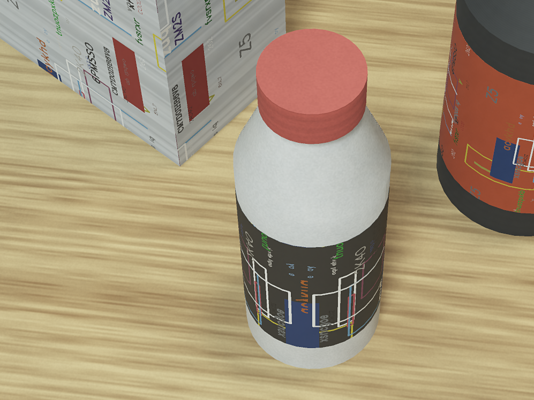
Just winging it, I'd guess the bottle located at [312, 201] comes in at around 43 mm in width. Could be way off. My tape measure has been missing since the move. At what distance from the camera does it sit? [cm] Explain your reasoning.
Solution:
Physical size ≈ 4.5 cm
Endpoints: (236, 204), (388, 192)
Size in pixels = √((388 - 236)² + (204 - 192)²) = 152 px
Focal length ≈ 1320 px
Depth = focal length × physical size / size in pixels = 1320 × 4.5 / 152 = 39.1 cm
